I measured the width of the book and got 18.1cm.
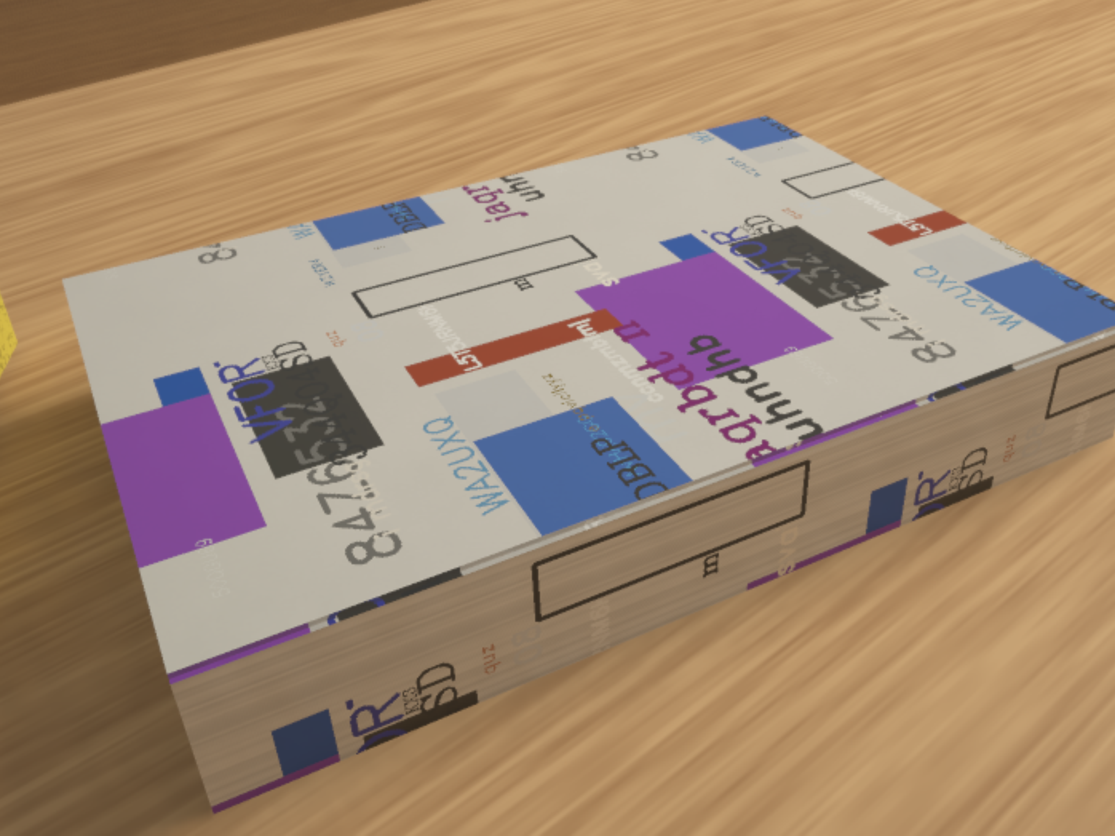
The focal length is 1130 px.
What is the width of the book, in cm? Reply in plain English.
It's 18.1cm, as stated.
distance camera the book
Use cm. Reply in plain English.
It's 19.2cm away.
